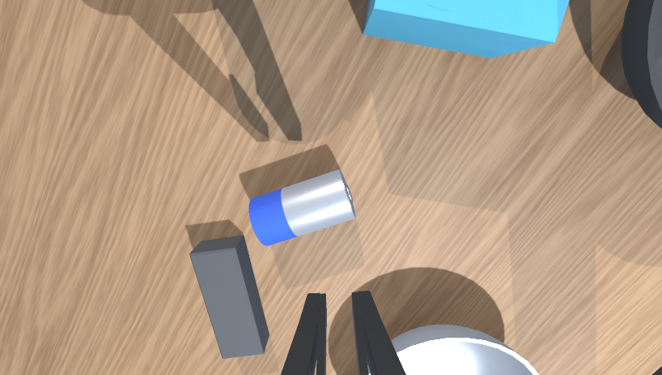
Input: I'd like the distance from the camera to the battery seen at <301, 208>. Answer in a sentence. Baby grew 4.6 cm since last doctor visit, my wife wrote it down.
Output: Seen from the camera, the battery seen at <301, 208> lies at a depth of 18.3 cm.
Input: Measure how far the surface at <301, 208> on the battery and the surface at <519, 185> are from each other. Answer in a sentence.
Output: The vector from the surface at <301, 208> on the battery to the surface at <519, 185> has a length of 15.1 cm.
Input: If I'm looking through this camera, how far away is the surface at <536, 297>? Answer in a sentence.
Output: The z-distance from the camera to the surface at <536, 297> is 23.5 cm.
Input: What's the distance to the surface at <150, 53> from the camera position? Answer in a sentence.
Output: In camera coordinates, the surface at <150, 53> has a depth of 19.1 cm.
